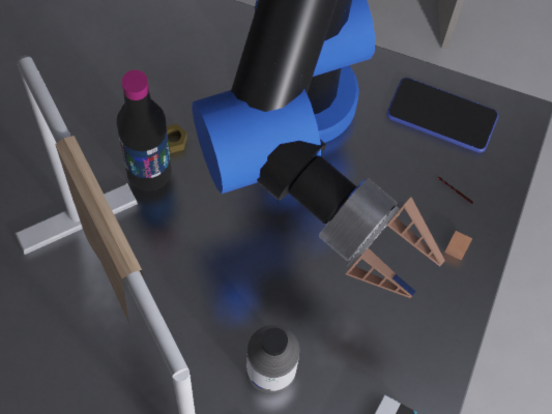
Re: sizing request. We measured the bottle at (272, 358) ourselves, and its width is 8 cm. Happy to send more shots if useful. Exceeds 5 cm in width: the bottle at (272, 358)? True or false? True.
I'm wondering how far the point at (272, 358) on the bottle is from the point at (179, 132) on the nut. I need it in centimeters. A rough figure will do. 51 cm.
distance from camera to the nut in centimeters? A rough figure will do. 199 cm.
